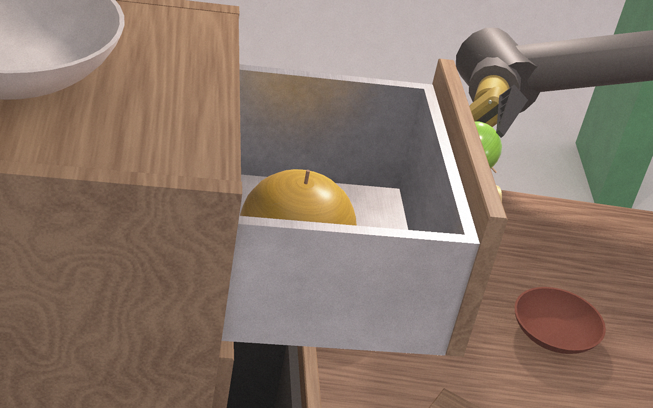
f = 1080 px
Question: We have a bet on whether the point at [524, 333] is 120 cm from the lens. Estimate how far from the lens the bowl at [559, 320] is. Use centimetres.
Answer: Along the camera's viewing axis, the bowl at [559, 320] is 141 cm out.

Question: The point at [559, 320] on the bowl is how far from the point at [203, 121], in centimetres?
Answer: The direct distance between the point at [559, 320] on the bowl and the point at [203, 121] works out to 86.4 cm.

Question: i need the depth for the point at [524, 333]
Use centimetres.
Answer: The depth of the point at [524, 333] is 135.8 cm.

